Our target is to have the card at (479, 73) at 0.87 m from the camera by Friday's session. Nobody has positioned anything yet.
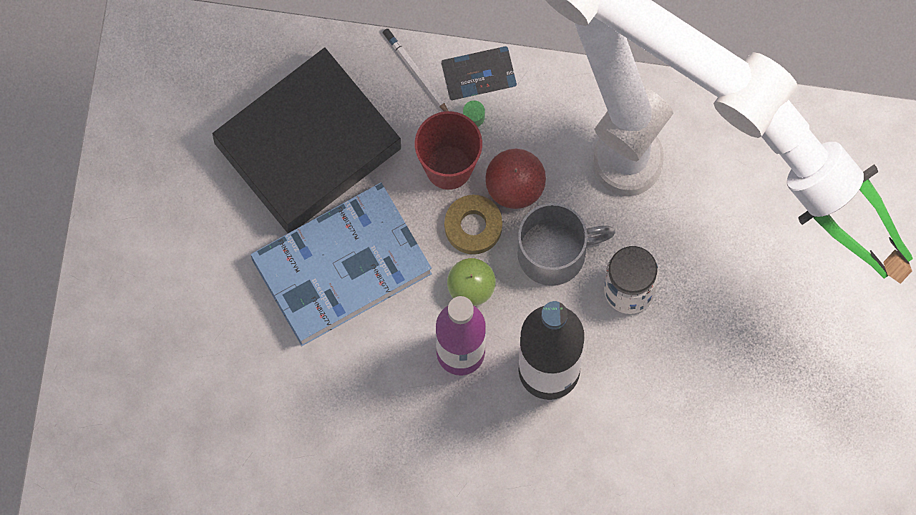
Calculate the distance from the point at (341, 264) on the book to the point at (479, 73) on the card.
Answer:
0.31 m
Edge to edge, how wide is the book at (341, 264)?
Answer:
0.13 m
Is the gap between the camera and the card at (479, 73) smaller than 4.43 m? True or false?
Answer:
false
